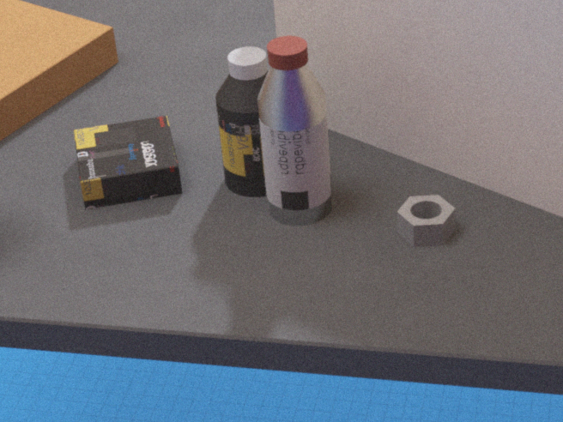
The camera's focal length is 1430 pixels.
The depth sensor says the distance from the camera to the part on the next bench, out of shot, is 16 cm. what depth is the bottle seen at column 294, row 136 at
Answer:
Roughly 107.4 cm
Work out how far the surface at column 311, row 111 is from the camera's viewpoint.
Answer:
Roughly 106.8 cm
